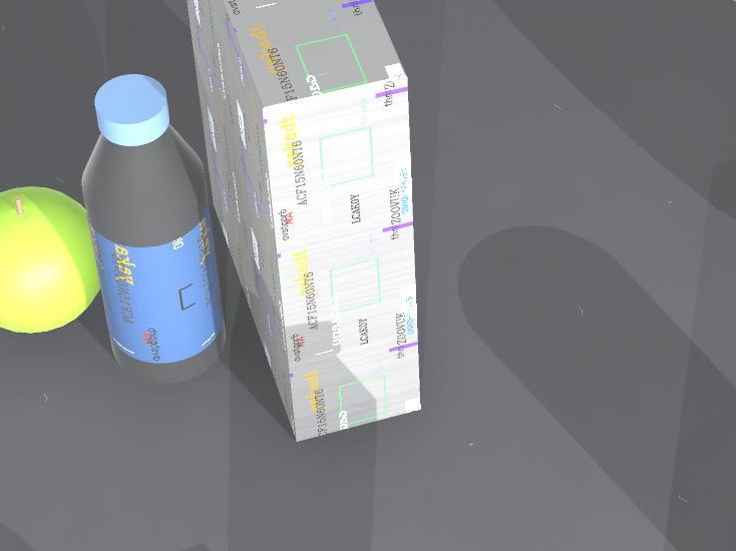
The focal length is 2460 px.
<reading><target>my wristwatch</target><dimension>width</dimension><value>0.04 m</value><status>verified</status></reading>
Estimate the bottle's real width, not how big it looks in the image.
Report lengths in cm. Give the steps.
Depth ≈ 107.7 cm
Edge pixels: (92, 236), (210, 220)
Size in pixels = sqrt((210 - 92)^2 + (236 - 220)^2) = 119 px
Real size = depth * size in pixels / focal length = 107.7 * 119 / 2460 = 5.2 cm
